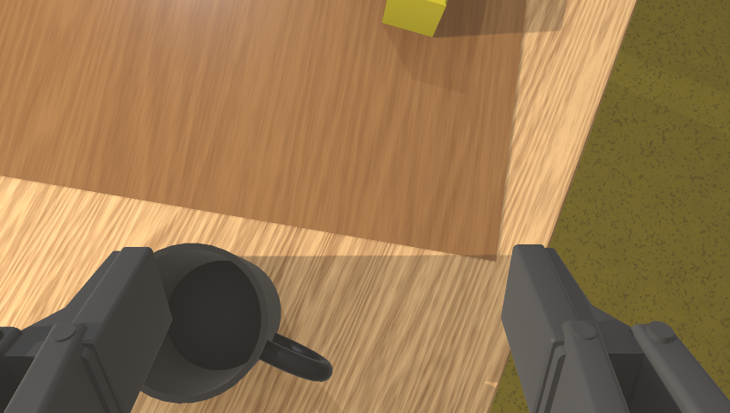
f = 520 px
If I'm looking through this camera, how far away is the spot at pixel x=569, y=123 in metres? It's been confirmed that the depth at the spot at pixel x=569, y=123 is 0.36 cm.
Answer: I think there's been a mix-up: it looks like 0.356 meters, not 0.36 cm.
